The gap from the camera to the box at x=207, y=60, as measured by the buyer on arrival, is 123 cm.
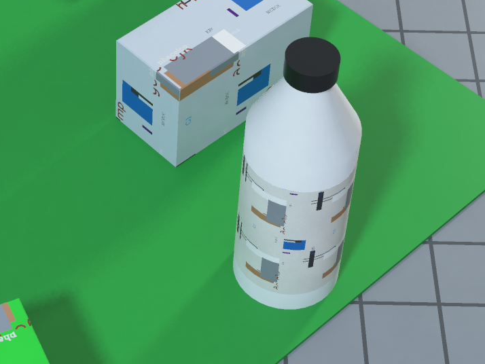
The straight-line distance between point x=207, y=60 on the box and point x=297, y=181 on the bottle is 18 cm.
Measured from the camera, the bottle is 108 cm away.
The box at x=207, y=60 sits 123 cm from the camera.
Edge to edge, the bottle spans 8 cm.
